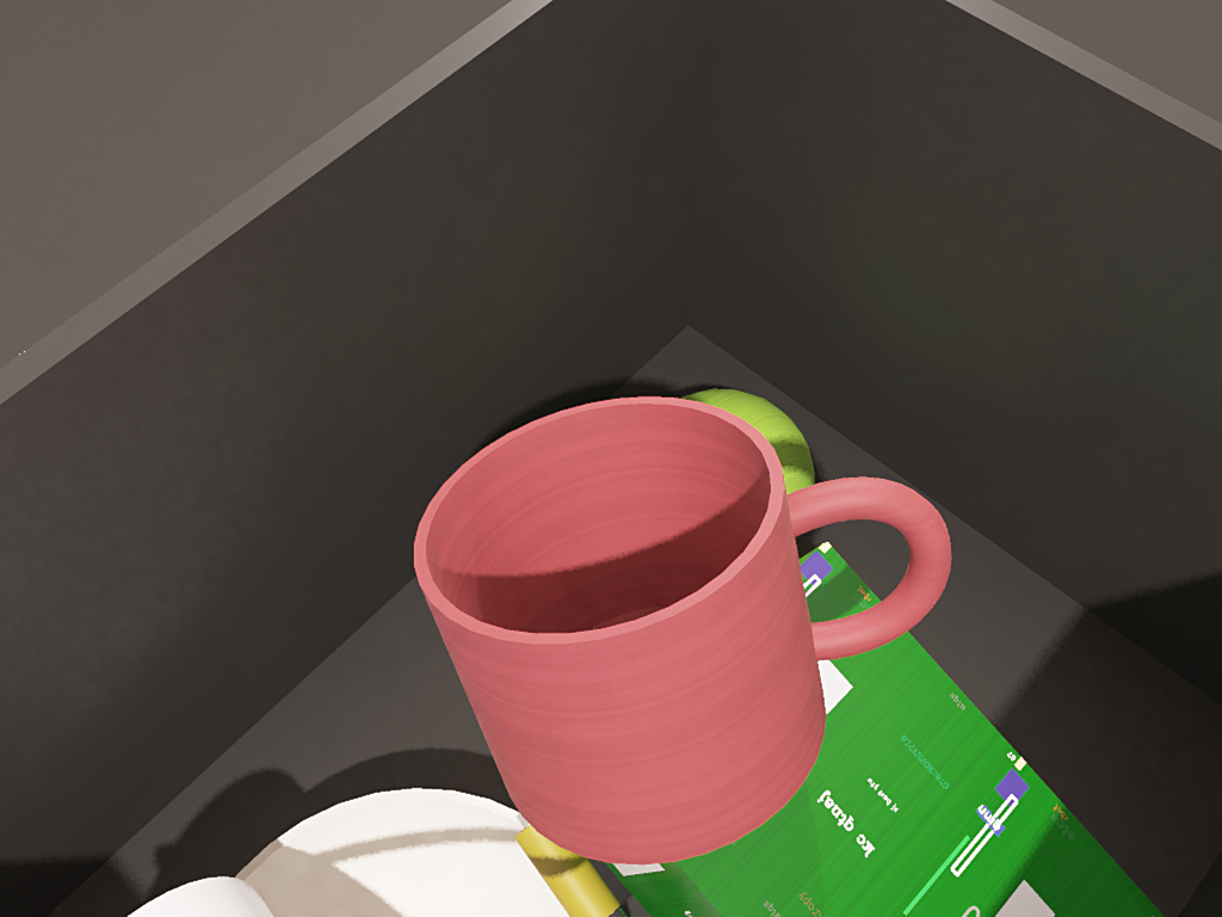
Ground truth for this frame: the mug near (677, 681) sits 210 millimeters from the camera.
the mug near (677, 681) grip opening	88 millimeters
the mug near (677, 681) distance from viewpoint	210 millimeters
